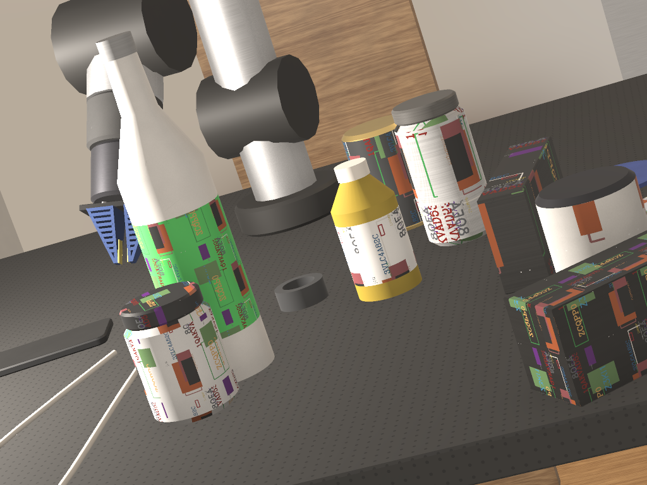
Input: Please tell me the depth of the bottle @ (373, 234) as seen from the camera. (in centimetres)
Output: 136.1 cm.
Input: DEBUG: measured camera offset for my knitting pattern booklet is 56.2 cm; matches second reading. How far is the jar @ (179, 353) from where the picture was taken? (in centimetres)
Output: 120.4 cm.
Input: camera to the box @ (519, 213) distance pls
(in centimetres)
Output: 125.1 cm.
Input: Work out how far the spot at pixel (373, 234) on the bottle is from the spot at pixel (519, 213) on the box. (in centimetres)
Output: 16 cm.
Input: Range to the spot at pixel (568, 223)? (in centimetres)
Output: 107.9 cm.
